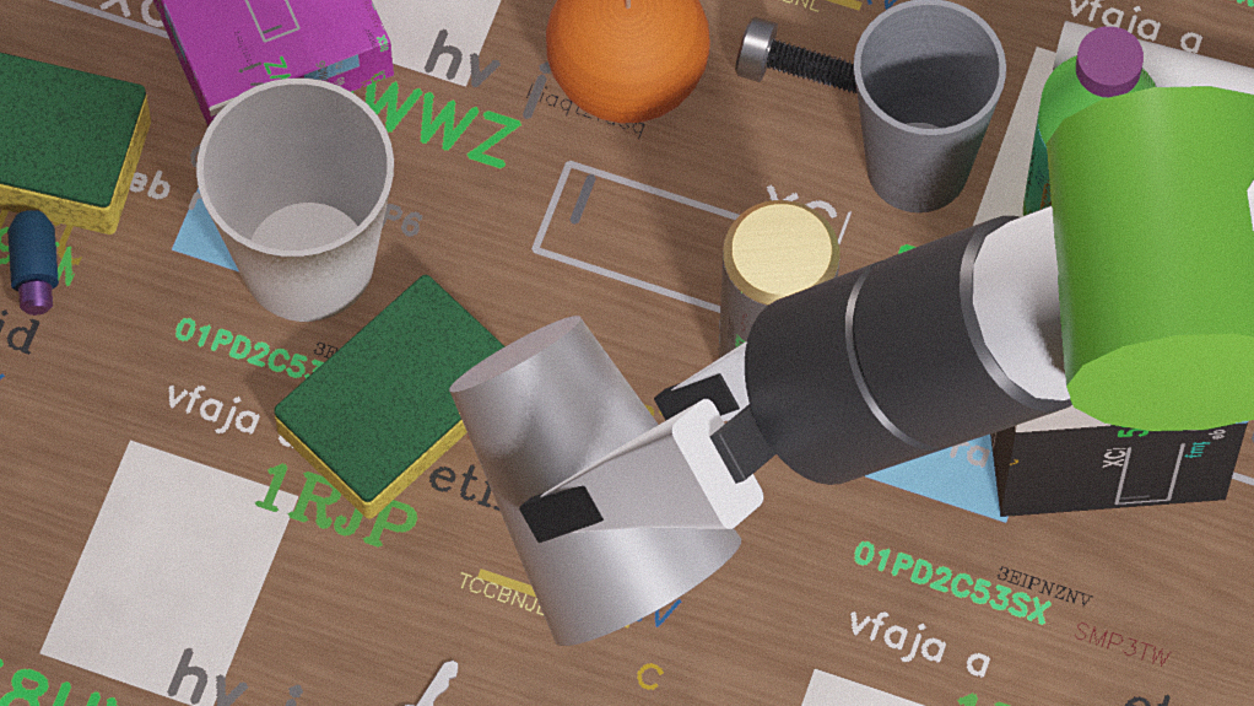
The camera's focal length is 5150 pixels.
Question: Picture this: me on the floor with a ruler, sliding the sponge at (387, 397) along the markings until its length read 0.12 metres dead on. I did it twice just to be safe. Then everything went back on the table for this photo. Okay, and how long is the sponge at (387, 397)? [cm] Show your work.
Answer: Actual size = 12.0 cm (given)
Answer: 12.0 cm
